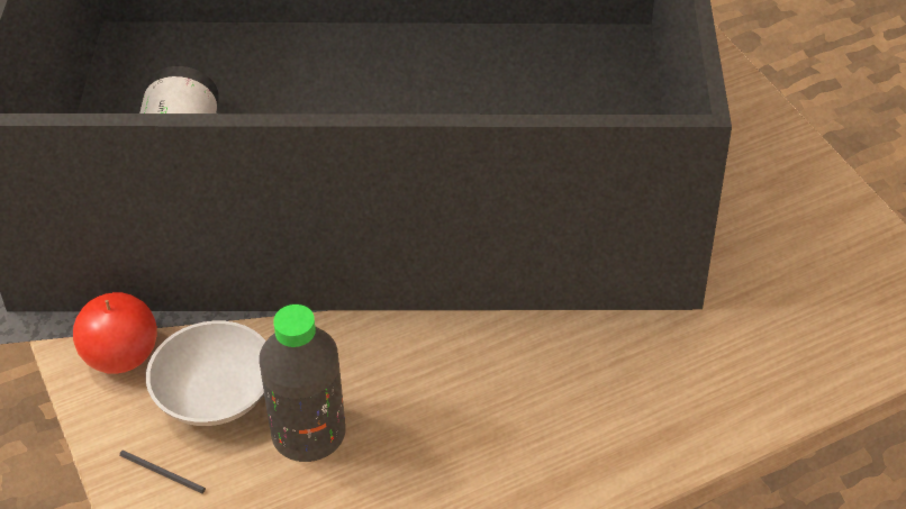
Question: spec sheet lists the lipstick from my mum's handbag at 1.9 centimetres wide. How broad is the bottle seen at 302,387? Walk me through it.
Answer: Depth ~ 115.6 cm
Opposite edges: (263, 387), (339, 378)
Size in the image = sqrt((339 - 263)**2 + (387 - 378)**2) = 77 px
Focal length ~ 1520 px
Actual size = depth * size in the image / focal length = 115.6 * 77 / 1520 = 5.9 cm
